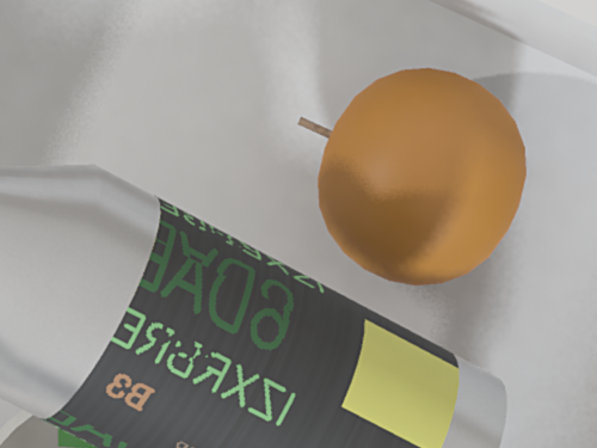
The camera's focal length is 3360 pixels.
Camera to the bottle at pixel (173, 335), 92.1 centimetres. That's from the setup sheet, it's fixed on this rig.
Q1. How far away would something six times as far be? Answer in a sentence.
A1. That comes to 552.6 centimetres.

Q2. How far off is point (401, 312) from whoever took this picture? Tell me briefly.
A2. 111 centimetres.

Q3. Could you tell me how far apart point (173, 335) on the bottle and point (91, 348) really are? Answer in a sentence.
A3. I get 2.3 centimetres.

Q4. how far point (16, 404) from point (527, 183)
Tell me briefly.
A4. 23.7 centimetres

